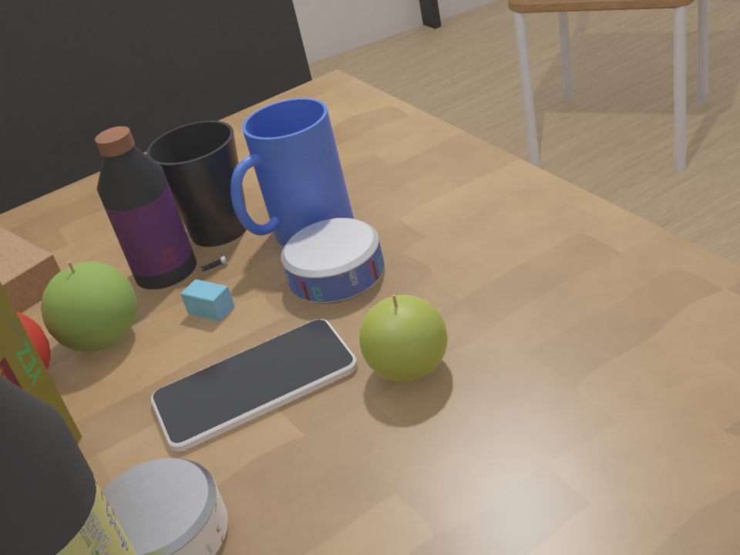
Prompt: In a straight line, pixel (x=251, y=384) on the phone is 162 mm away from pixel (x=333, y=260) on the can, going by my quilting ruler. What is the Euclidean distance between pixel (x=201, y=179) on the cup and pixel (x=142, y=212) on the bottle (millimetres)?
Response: Straight line: 82 mm.

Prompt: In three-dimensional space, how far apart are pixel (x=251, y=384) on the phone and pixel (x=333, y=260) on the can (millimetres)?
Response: 162 mm, as you mentioned.

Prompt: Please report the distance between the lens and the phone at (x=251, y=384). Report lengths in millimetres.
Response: The camera is 872 mm from the phone at (x=251, y=384).

